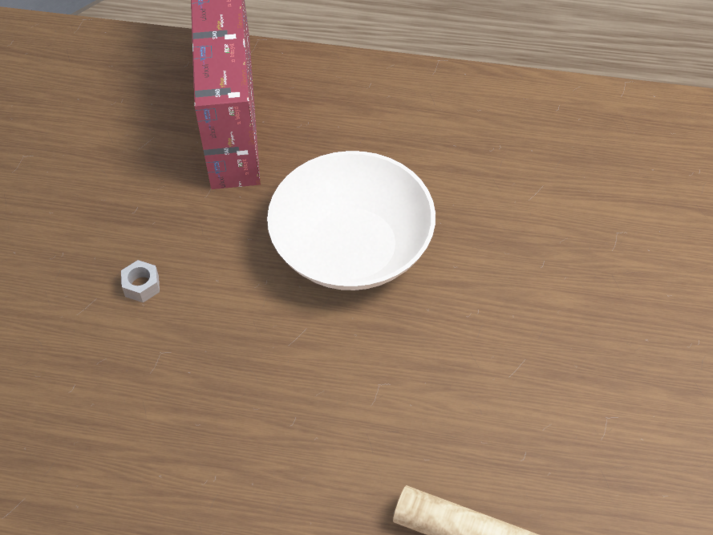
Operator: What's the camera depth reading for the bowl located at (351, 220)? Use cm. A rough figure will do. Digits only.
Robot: 86
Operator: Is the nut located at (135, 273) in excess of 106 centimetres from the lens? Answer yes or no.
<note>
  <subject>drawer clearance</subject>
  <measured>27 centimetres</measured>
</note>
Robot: no
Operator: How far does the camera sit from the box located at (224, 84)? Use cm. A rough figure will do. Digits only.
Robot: 82
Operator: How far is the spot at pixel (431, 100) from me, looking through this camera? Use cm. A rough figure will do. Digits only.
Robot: 94
